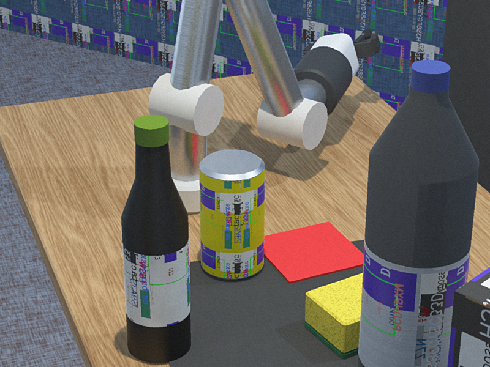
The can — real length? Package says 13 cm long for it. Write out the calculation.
Real size = 13.0 cm (as stated)
No estimate is needed, so the answer is 13.0 cm.
